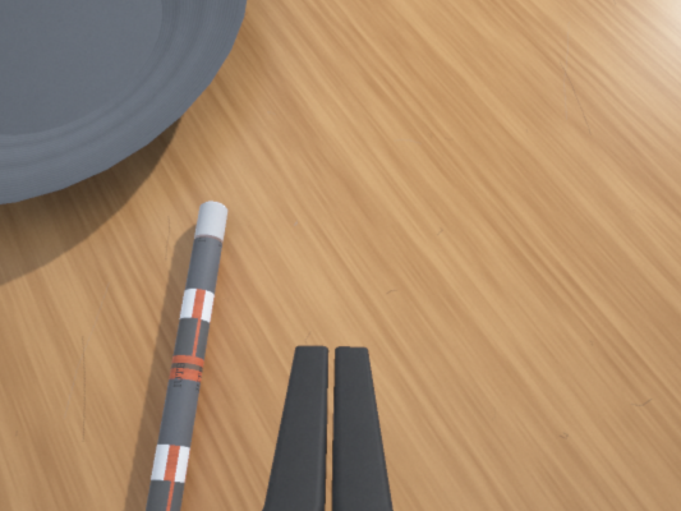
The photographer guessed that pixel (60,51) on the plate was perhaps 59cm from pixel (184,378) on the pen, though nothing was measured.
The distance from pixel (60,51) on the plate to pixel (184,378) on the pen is 16cm.
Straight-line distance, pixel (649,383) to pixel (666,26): 15cm.
